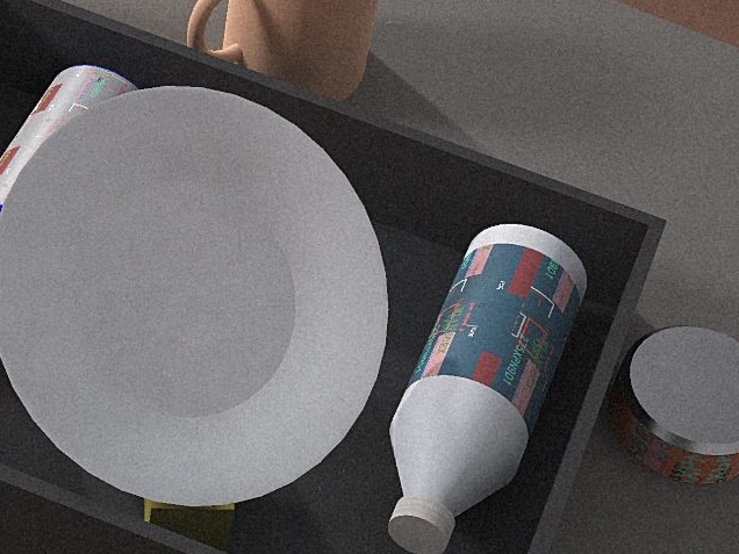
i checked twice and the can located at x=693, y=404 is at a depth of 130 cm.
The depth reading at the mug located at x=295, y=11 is 140 cm.
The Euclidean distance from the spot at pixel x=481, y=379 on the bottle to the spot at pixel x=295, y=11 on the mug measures 31 cm.
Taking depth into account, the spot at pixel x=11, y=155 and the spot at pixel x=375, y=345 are 26 cm apart.
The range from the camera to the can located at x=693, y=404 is 130 cm.
